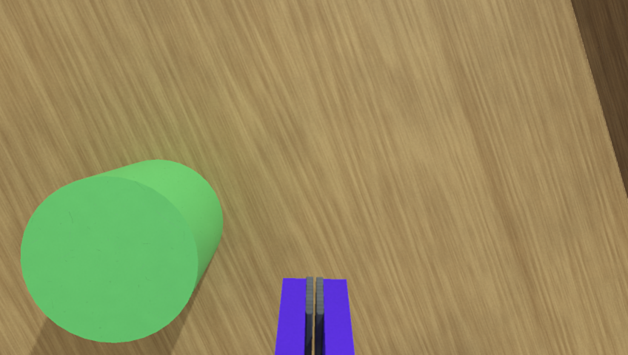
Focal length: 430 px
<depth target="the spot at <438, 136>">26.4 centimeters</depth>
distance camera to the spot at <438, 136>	26.4 centimeters
